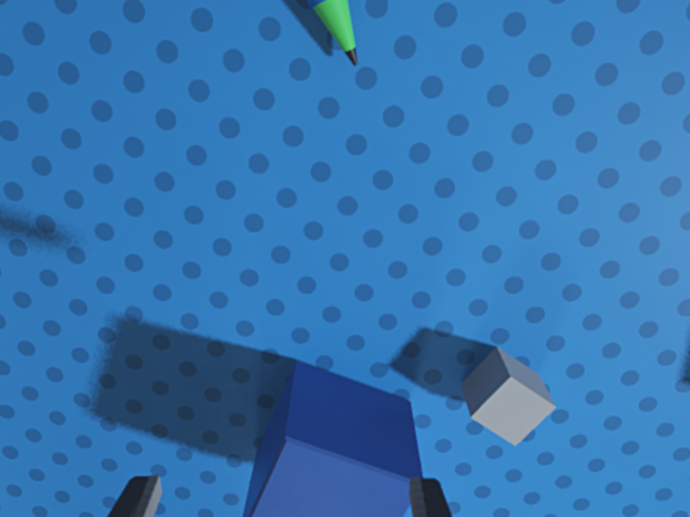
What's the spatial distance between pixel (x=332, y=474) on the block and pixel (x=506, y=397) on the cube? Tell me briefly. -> I'd say 0.059 meters.
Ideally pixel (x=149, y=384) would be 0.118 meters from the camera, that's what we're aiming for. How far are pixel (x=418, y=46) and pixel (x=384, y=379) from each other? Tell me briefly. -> Somewhere around 0.106 meters.
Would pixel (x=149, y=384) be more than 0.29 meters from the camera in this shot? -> no
